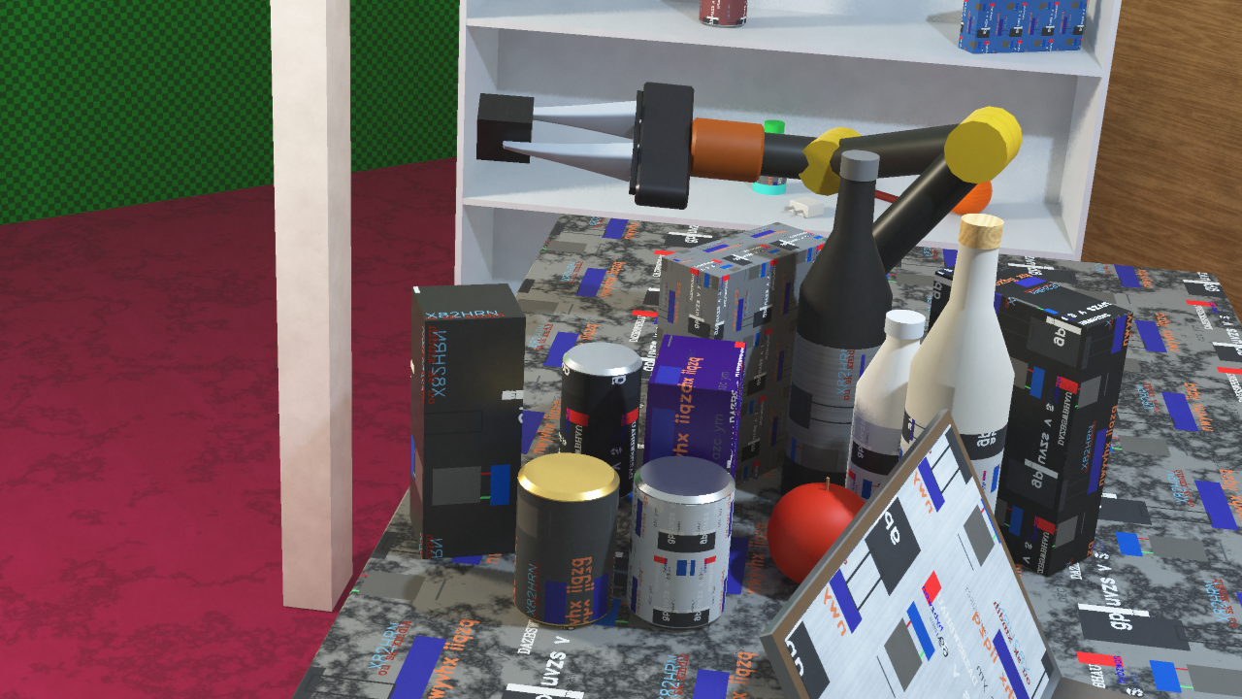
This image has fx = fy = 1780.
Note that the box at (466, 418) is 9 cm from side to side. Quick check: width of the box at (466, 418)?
9 cm
